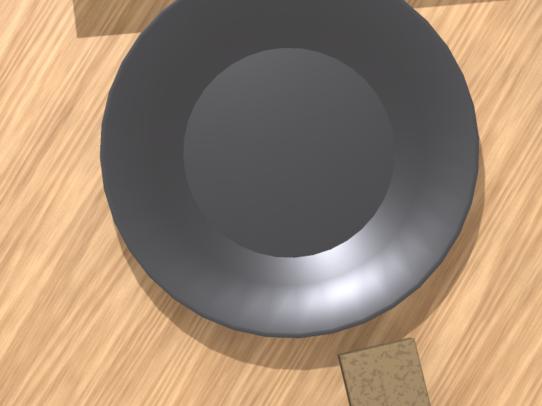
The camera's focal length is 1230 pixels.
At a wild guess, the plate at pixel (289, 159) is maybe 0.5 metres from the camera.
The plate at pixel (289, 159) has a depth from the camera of 0.74 metres.
